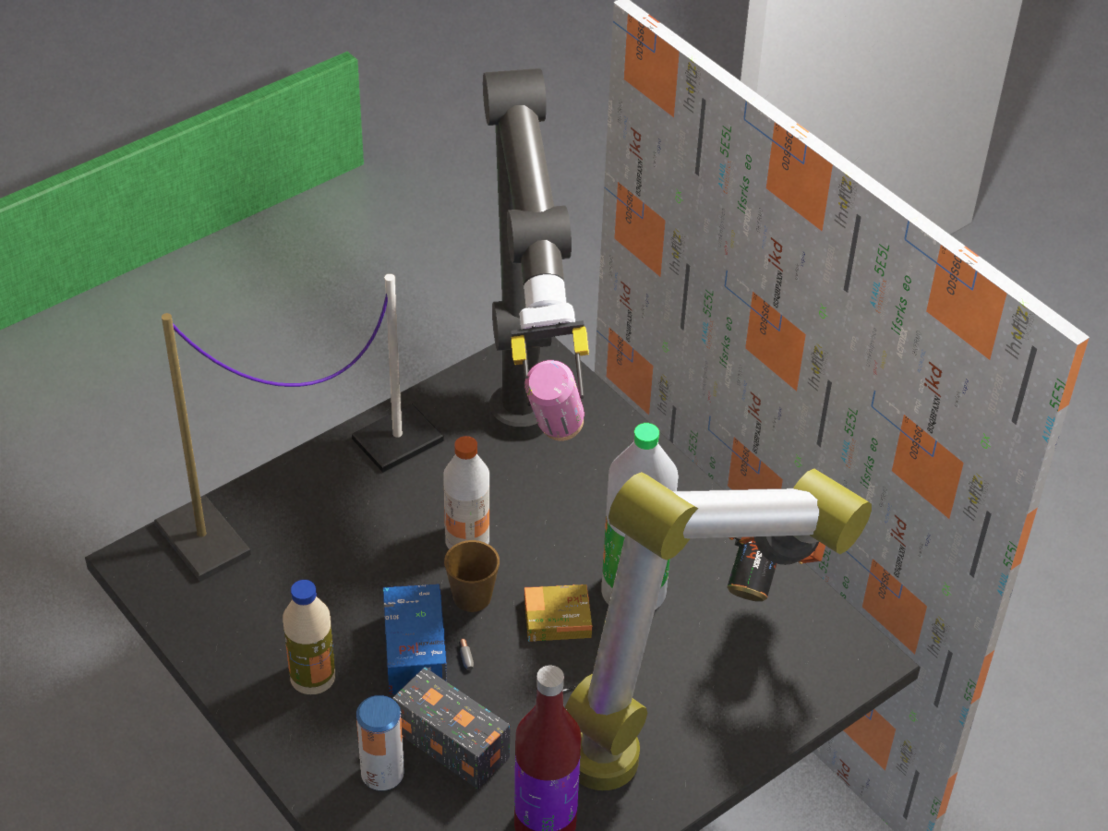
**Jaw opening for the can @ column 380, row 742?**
about 0.05 m

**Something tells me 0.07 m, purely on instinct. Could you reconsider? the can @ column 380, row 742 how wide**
about 0.05 m

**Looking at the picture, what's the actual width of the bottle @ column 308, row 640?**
about 0.06 m

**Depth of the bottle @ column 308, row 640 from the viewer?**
about 2.47 m

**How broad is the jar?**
about 0.06 m

